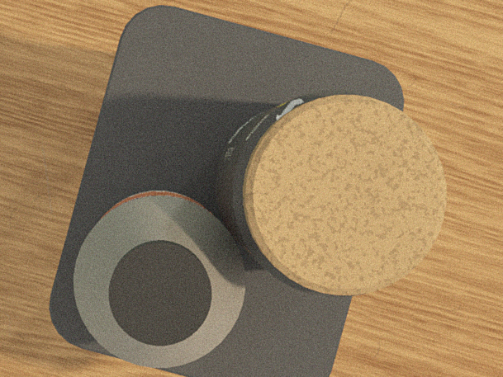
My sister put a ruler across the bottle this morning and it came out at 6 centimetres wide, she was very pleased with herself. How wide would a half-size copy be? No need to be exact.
3 centimetres.
